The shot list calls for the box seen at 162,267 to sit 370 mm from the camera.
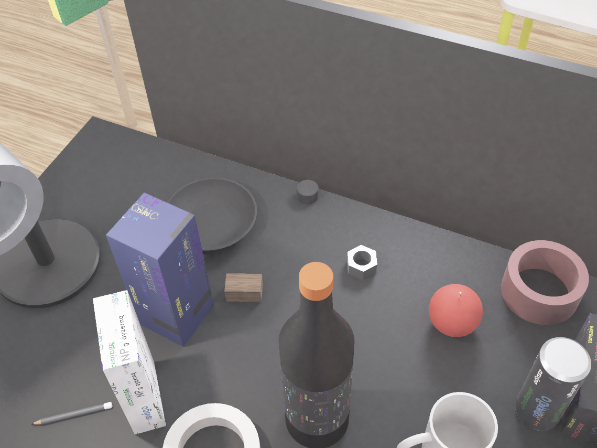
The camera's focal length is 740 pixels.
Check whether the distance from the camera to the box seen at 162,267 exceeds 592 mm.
yes
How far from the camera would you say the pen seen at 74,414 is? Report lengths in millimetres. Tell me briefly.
The camera sees the pen seen at 74,414 at a depth of 887 mm.
